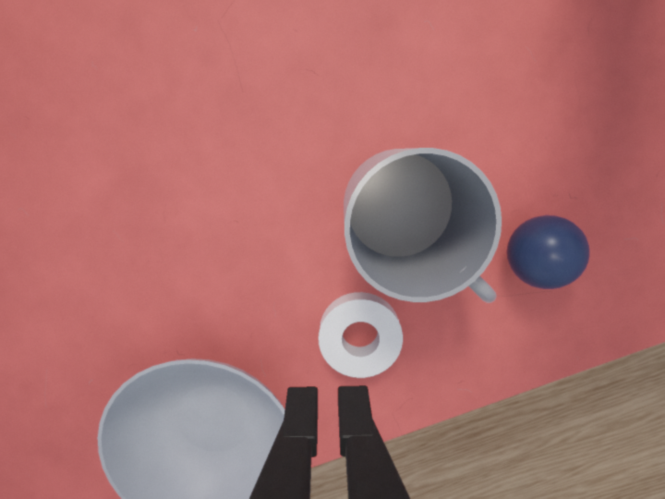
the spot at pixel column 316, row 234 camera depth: 358 millimeters
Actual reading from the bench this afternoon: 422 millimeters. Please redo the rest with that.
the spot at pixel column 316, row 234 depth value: 422 millimeters
